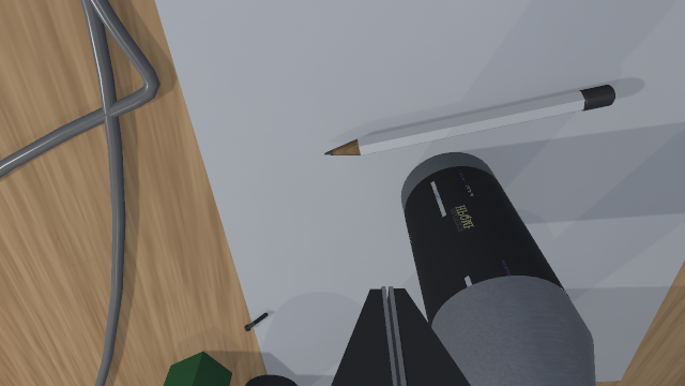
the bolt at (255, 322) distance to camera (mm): 286
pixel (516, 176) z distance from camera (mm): 225
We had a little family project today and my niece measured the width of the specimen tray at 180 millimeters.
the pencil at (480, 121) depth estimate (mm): 197
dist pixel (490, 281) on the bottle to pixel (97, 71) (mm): 189
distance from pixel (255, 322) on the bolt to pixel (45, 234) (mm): 141
